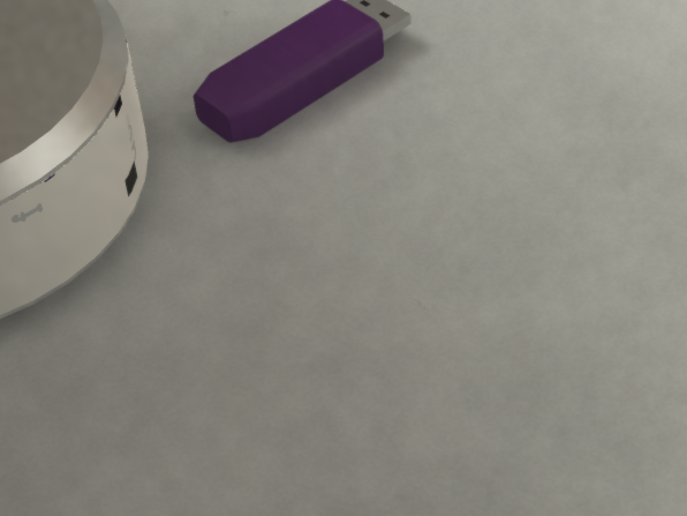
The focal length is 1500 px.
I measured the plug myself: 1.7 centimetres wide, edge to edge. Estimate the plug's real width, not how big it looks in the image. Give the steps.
Physical size ≈ 1.7 cm (your figure)
Answer: 1.7 cm
